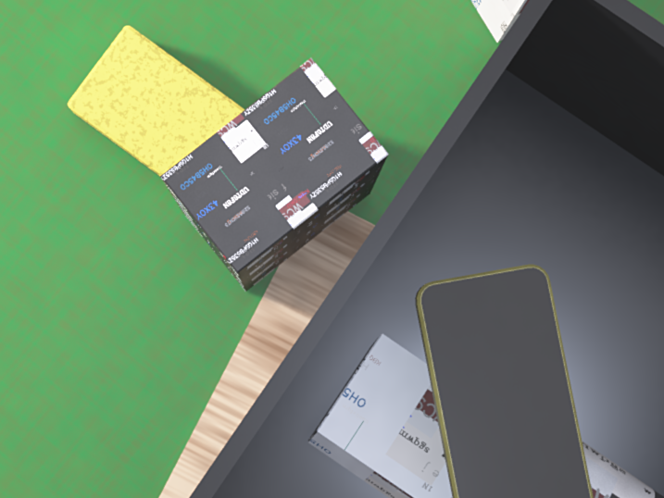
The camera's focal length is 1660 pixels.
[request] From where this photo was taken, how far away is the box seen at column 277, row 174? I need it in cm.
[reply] 80.3
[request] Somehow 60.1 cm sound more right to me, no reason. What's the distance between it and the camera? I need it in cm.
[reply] 80.3
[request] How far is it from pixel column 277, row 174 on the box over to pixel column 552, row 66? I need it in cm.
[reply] 19.6
